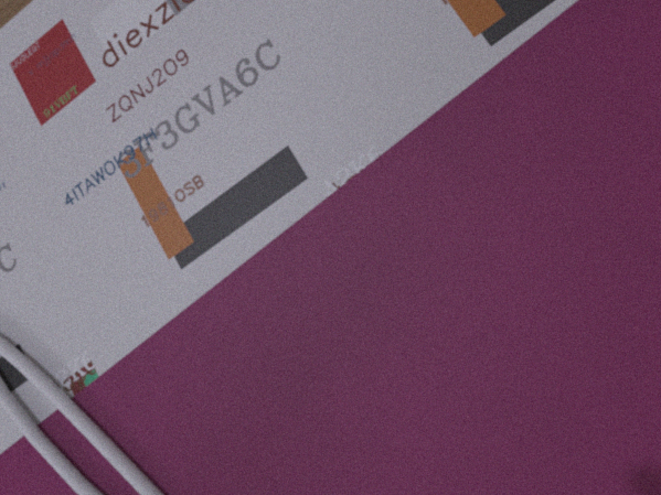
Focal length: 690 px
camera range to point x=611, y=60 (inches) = 9.4
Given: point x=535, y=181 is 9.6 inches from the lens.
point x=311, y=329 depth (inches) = 10.5
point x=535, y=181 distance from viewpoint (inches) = 9.6
